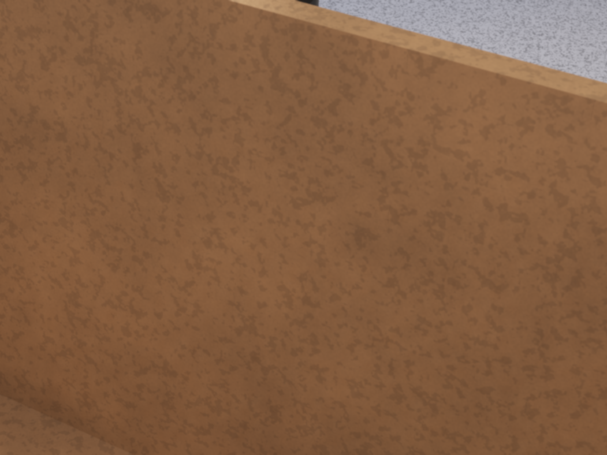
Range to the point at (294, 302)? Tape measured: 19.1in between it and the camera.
19.1in

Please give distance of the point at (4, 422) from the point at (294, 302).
Approx. 7.9in

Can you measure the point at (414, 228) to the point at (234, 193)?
Approx. 3in

